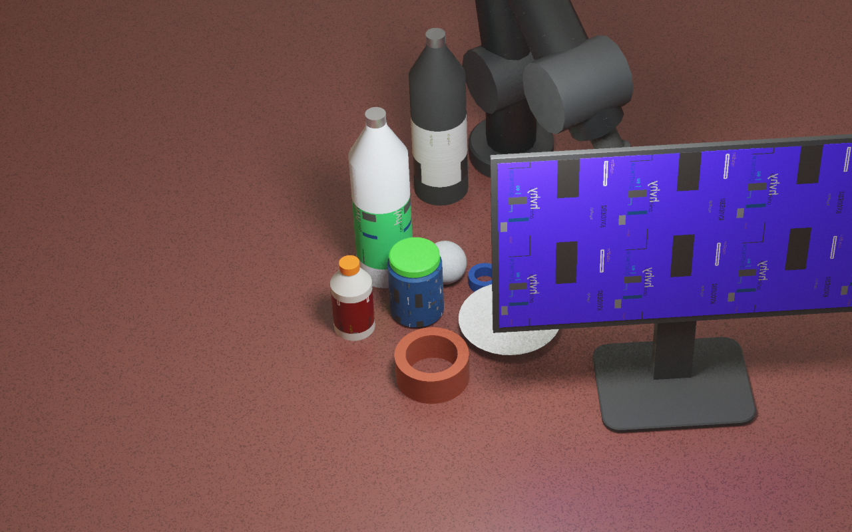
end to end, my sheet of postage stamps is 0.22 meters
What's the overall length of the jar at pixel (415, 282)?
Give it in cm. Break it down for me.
Distance ≈ 285.9 cm
Opposite edges: (413, 237), (417, 326)
Size in pixels = √((417 - 413)² + (326 - 237)²) = 89 px
Focal length ≈ 1920 px
Actual size = distance · size in pixels / focal length = 285.9 · 89 / 1920 = 13.3 cm
